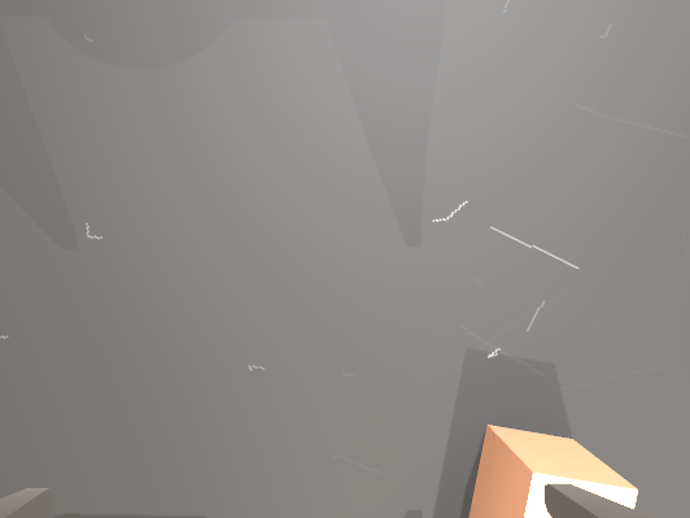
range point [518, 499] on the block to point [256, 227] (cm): 10.7
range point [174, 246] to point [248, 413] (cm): 5.7
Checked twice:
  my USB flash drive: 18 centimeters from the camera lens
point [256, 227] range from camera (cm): 18.3
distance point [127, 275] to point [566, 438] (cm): 14.8
